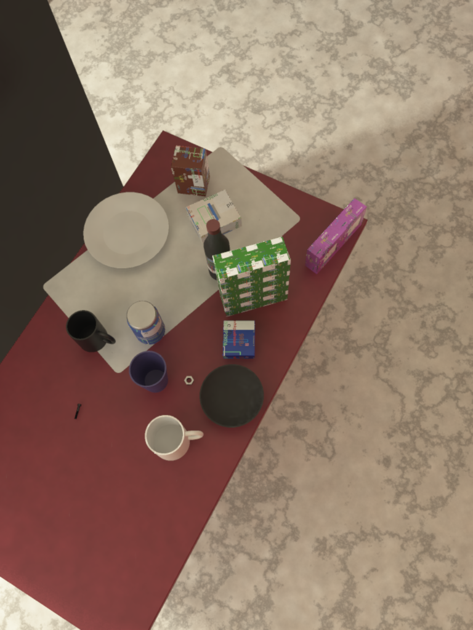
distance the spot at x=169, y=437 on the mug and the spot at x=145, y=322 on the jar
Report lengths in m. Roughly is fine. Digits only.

0.3

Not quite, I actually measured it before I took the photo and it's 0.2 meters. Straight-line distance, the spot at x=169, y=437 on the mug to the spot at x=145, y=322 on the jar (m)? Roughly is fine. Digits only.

0.2

